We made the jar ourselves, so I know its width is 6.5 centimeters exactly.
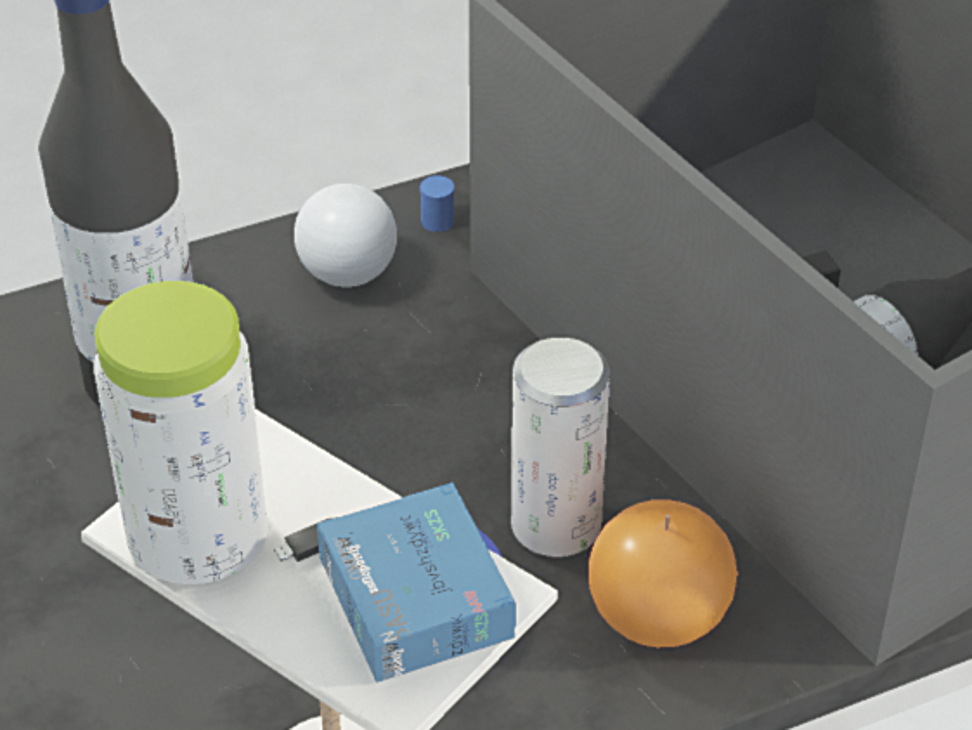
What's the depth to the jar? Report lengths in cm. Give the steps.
True size ~ 6.5 cm (given)
Endpoints: (108, 444), (255, 420)
Apparent size = sqrt((255 - 108)**2 + (444 - 420)**2) = 149 px
Focal length ~ 2140 px
Distance from the camera = focal length * true size / apparent size = 2140 * 6.5 / 149 = 93.4 cm
